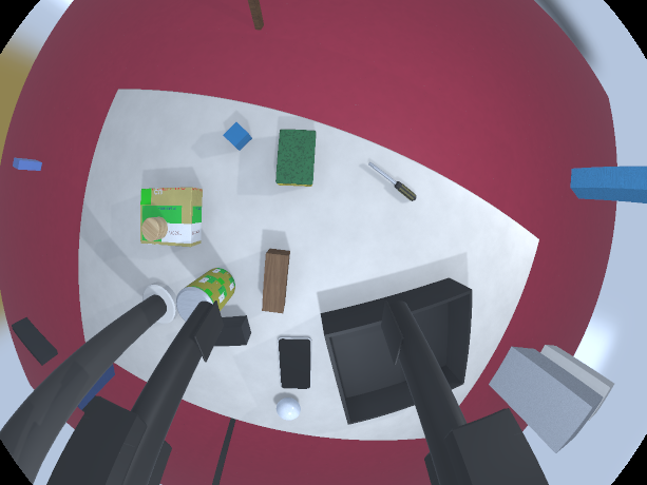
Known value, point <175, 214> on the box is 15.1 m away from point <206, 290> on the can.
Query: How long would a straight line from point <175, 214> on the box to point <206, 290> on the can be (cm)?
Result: About 15.1 centimeters, going by the photo. Is 15.1 m a typo?
